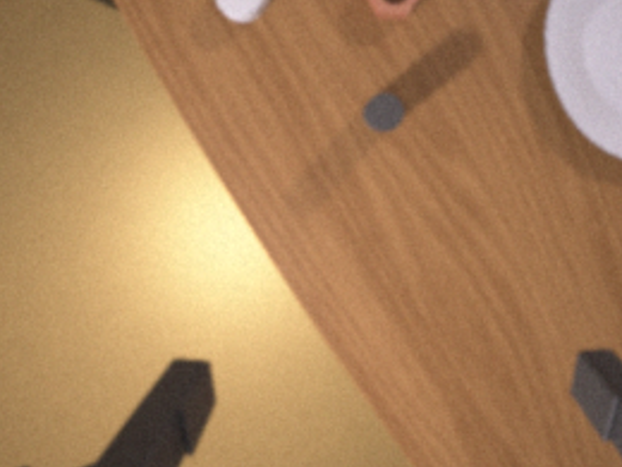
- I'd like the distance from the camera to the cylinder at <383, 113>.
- ~342 mm
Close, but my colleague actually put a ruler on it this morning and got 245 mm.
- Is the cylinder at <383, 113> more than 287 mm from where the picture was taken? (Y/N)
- N
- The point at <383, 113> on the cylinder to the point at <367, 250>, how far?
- ~90 mm
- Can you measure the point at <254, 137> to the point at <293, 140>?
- ~23 mm
